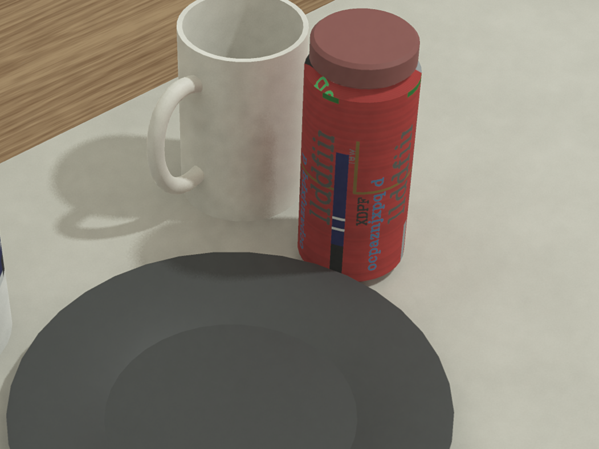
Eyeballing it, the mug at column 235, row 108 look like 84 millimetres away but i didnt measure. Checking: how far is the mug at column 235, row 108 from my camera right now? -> Roughly 786 millimetres.
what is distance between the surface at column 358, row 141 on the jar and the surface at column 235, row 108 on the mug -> Roughly 88 millimetres.
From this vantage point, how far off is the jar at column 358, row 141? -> Roughly 730 millimetres.
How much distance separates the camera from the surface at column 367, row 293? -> Roughly 774 millimetres.
